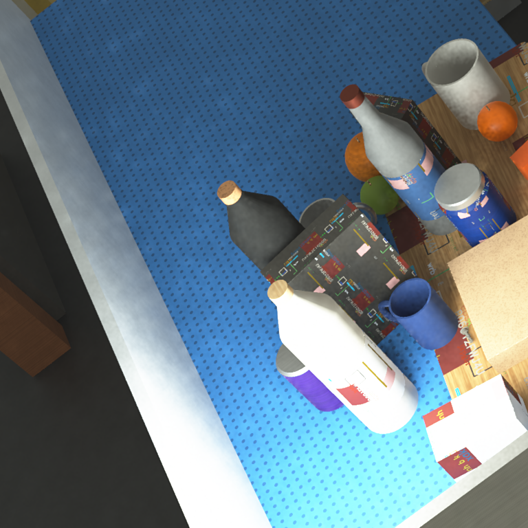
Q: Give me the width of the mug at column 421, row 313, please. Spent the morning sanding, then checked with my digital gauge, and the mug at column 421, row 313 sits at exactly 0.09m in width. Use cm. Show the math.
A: Physical span = 9.0 cm (given)
Answer: 9.0 cm
